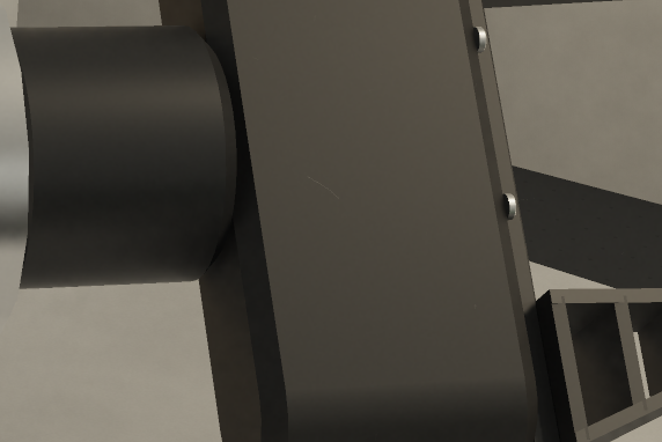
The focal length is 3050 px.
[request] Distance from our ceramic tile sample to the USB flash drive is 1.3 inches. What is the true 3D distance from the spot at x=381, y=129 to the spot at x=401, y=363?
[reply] Roughly 1.8 inches in a straight line.
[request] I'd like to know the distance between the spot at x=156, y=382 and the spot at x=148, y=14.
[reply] Around 74.5 inches, point to point.
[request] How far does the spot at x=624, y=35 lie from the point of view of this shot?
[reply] 103.5 inches, roughly.
